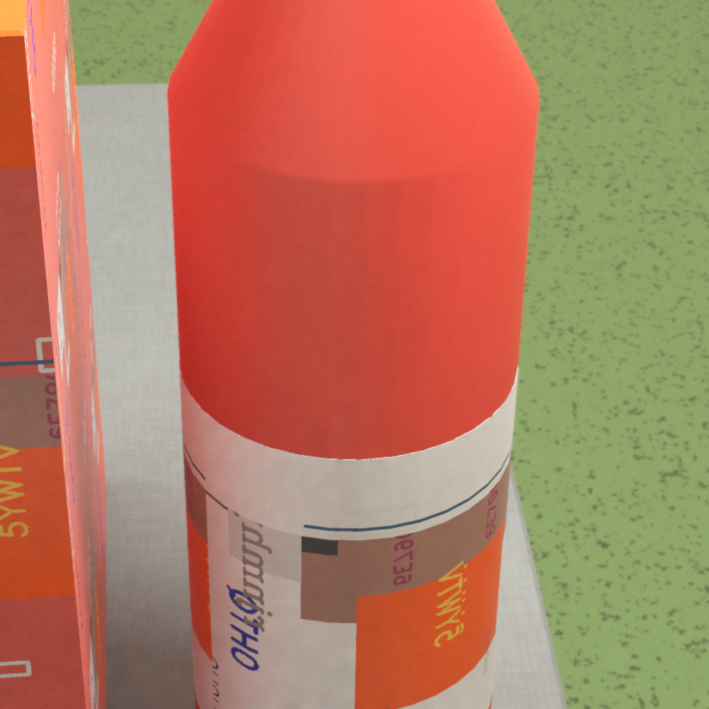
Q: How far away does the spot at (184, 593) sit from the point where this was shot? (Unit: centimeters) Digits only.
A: 65
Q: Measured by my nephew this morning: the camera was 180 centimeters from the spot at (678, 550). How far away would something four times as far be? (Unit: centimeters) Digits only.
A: 720
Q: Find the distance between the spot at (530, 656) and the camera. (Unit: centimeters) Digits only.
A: 65
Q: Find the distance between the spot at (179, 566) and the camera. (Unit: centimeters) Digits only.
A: 68
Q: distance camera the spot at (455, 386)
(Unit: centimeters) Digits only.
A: 47
